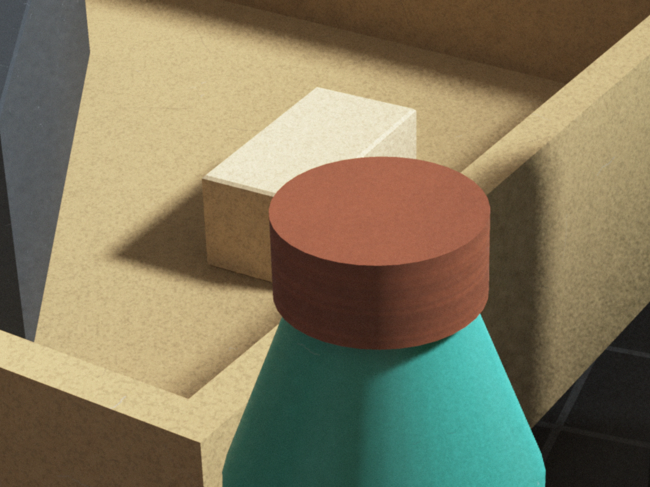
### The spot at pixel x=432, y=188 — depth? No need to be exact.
Close to 11 inches.

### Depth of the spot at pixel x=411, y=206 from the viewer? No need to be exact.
I'd estimate 11 inches.

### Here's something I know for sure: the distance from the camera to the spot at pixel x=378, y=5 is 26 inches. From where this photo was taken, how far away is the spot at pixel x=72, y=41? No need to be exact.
That's 24 inches.

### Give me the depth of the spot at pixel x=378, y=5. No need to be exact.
The stated value is 26 inches.

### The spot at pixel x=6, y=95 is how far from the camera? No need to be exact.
19 inches.

